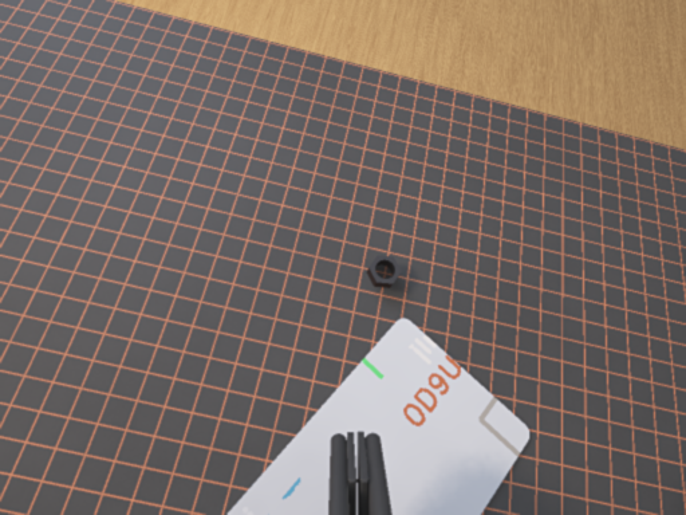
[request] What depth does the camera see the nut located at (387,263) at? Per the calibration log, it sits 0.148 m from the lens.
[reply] 0.148 m
